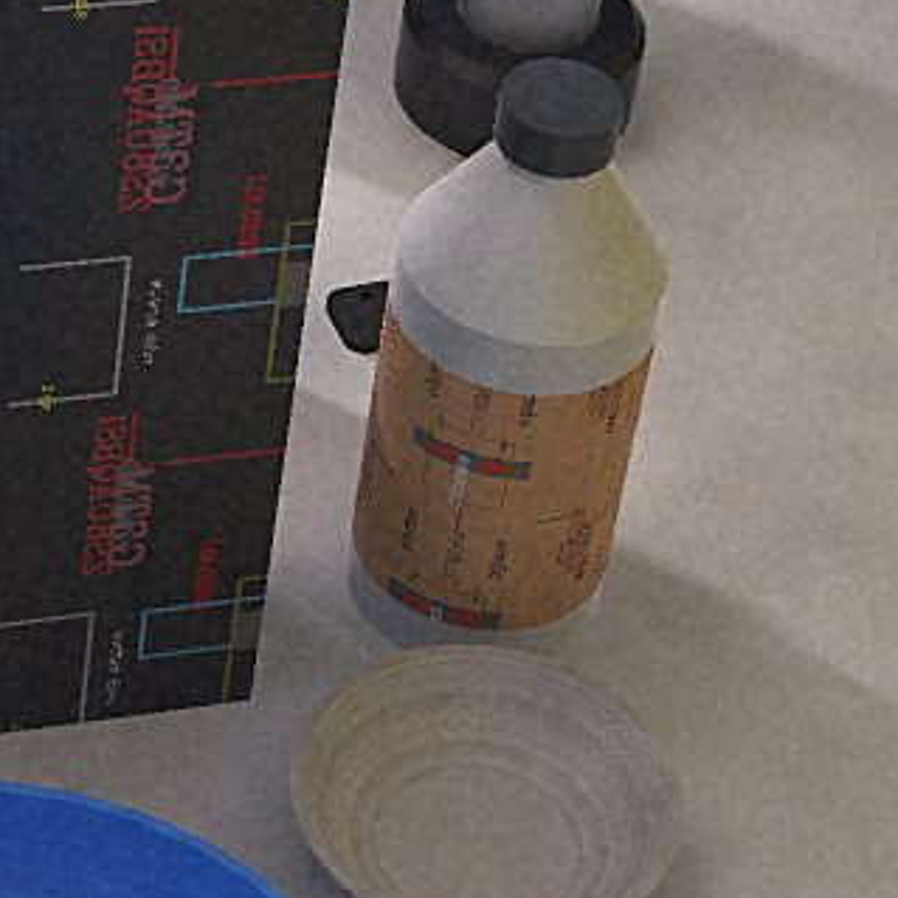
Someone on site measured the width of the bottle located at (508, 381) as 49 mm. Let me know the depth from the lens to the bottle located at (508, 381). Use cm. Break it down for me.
Actual span = 4.9 cm (your figure)
Opposite edges: (380, 336), (644, 380)
Span in pixels = √((644 − 380)² + (380 − 336)²) = 268 px
Focal length ≈ 4100 px
Distance from the camera = focal length × actual span ÷ span in pixels = 4100 × 4.9 ÷ 268 = 75.0 cm
